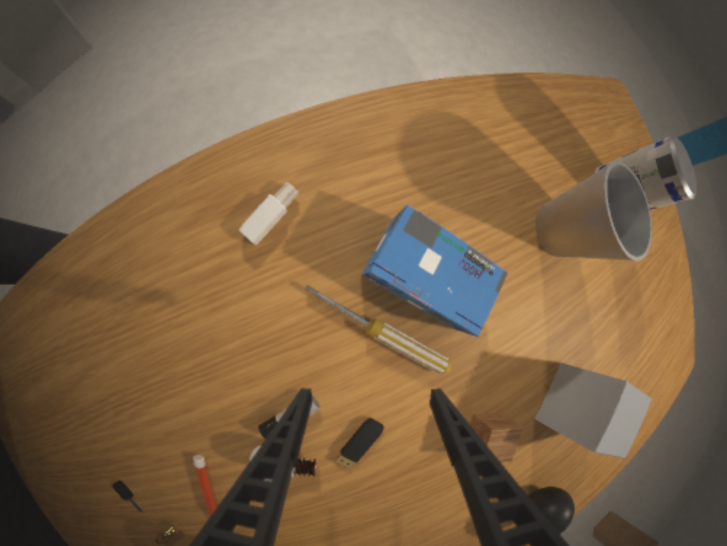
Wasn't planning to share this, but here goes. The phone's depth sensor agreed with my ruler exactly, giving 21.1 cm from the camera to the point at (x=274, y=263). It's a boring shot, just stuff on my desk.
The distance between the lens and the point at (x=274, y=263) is 21.1 cm.
